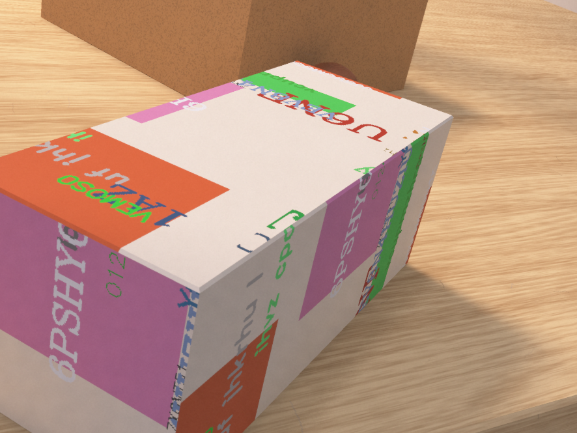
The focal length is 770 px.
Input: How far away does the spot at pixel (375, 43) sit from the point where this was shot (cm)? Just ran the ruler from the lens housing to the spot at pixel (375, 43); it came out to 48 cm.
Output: 48 cm.
